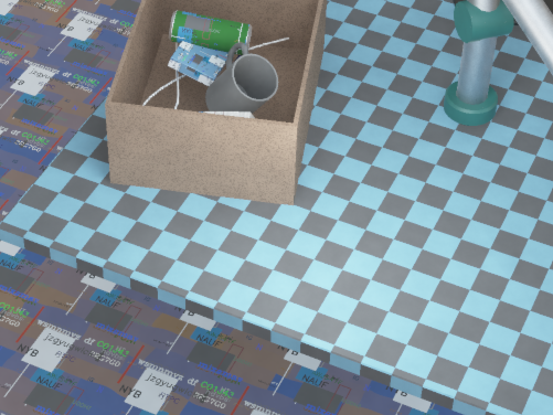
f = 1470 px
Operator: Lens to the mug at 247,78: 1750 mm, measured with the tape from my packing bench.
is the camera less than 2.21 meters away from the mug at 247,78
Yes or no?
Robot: Yes.
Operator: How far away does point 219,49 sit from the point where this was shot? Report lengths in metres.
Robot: 1.78 meters.
